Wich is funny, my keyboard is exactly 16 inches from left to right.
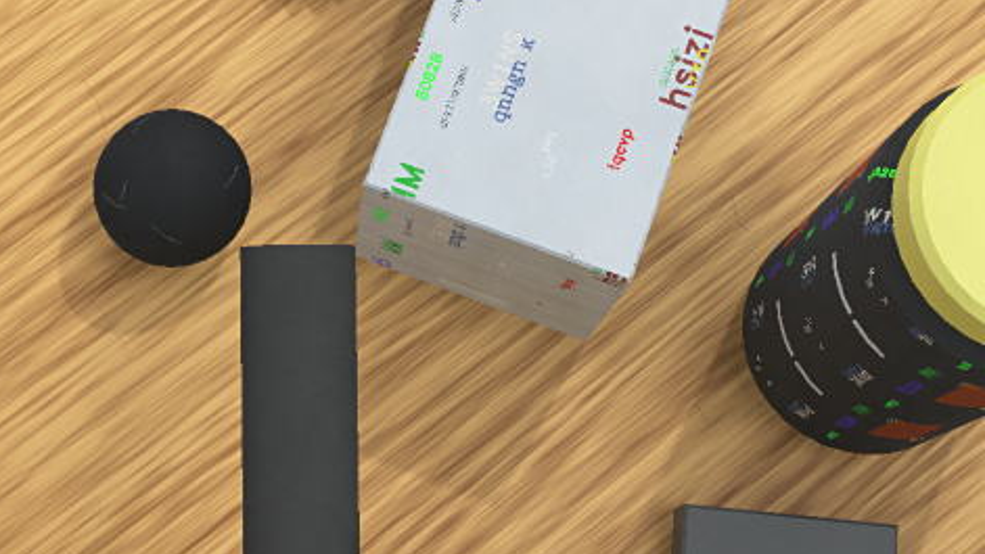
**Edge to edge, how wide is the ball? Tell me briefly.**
roughly 1.5 inches

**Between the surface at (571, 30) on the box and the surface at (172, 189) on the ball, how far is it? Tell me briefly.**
The distance is about 4 inches.

